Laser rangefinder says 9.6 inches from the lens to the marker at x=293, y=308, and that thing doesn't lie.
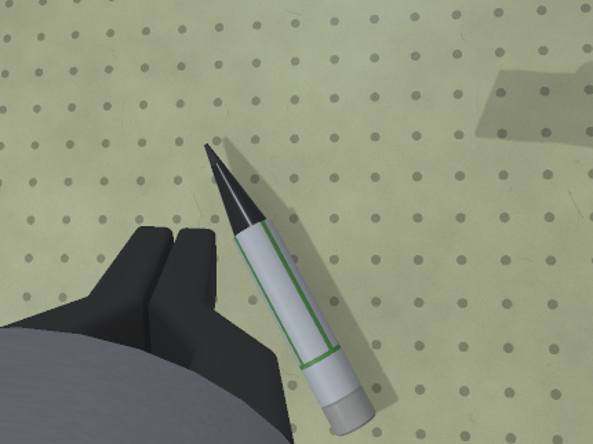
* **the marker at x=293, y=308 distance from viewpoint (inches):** 9.6
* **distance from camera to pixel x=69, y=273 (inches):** 11
